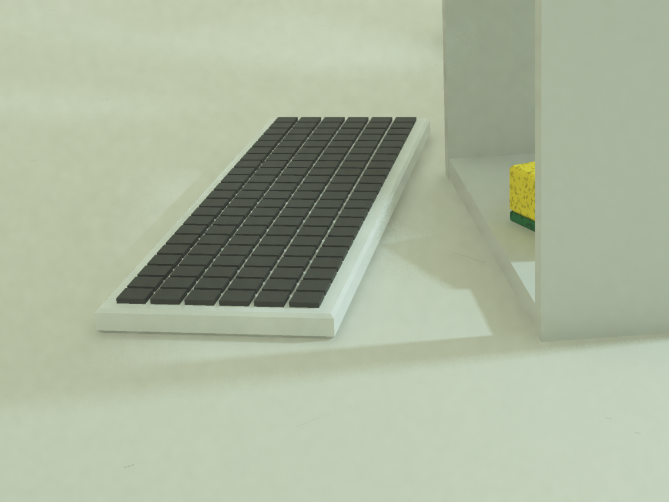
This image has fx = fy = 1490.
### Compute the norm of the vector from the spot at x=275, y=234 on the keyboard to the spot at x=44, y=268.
143 millimeters

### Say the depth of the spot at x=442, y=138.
1168 millimeters

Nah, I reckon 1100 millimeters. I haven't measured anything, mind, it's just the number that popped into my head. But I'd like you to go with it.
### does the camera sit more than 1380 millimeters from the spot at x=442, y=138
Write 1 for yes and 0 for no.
0

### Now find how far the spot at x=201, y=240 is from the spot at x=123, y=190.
192 millimeters

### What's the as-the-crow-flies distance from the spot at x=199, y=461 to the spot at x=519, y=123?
479 millimeters

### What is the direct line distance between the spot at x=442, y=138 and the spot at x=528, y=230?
290 millimeters

